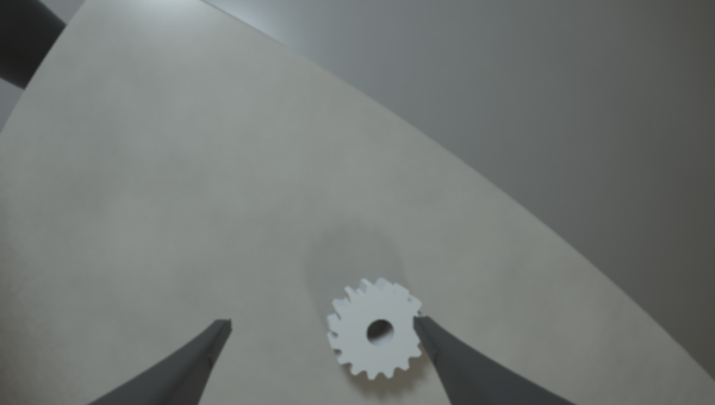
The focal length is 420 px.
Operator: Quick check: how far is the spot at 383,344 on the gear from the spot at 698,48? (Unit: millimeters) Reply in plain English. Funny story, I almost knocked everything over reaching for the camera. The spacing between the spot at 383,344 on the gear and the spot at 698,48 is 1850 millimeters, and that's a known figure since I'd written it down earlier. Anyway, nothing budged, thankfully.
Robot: Straight line: 1850 mm.
